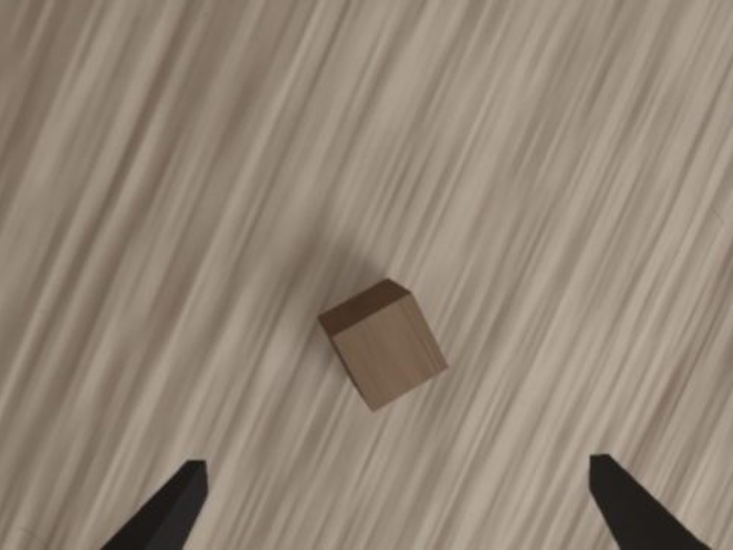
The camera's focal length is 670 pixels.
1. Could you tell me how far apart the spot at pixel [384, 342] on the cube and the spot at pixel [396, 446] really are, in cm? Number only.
5.9
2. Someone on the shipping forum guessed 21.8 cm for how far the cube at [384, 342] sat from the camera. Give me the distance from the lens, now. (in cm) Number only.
21.6
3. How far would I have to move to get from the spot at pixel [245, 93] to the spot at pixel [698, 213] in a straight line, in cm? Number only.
18.7
